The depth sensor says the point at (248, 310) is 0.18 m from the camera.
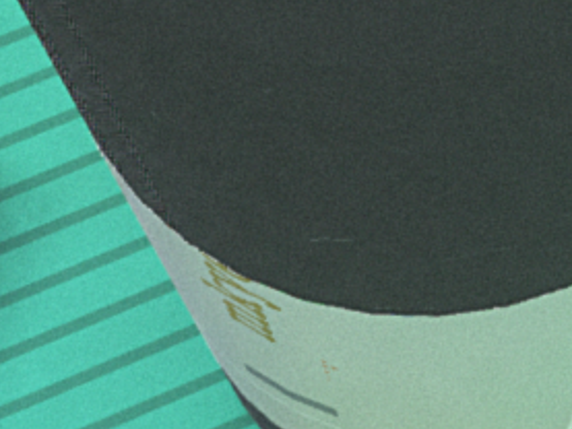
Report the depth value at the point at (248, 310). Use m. 0.18 m
